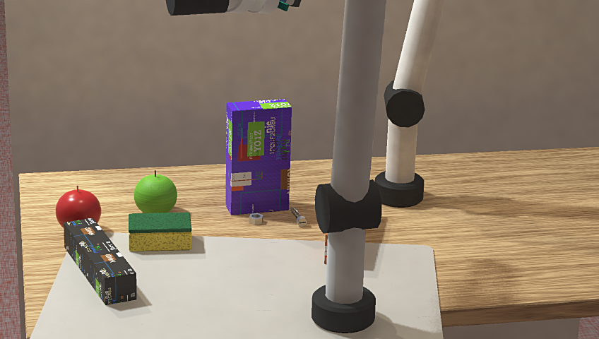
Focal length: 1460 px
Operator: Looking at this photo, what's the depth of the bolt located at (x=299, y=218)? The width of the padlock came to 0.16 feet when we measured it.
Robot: The bolt located at (x=299, y=218) has a depth from the camera of 7.1 feet.
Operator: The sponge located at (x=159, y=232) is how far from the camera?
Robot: Along the camera's viewing axis, the sponge located at (x=159, y=232) is 6.7 feet out.
